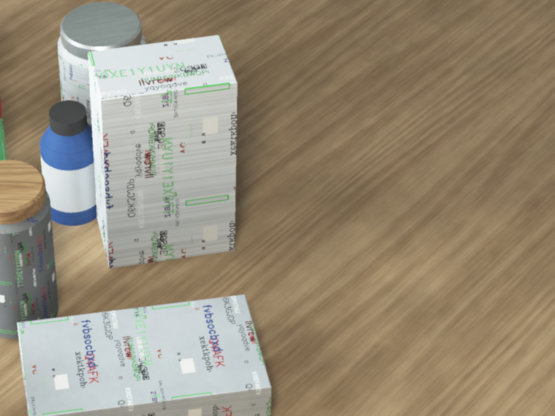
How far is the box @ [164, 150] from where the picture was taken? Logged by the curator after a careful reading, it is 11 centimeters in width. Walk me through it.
Actual size ≈ 11.0 cm (as stated)
Edges: (93, 155), (236, 147)
Size in the image = √((236 − 93)² + (155 − 147)²) = 143 px
Focal length ≈ 1630 px
Depth = focal length × actual size / size in the image = 1630 × 11.0 / 143 = 125.4 cm
